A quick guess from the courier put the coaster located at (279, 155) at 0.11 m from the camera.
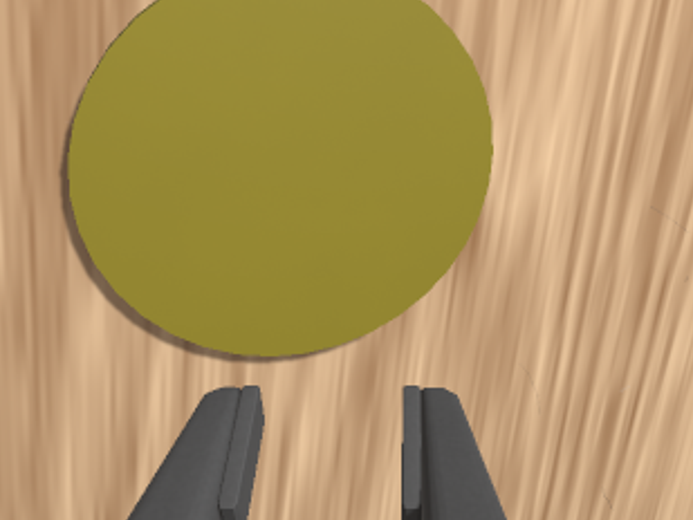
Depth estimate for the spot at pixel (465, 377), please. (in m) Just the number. 0.236
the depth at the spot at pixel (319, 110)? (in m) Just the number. 0.185
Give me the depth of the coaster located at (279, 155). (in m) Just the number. 0.188
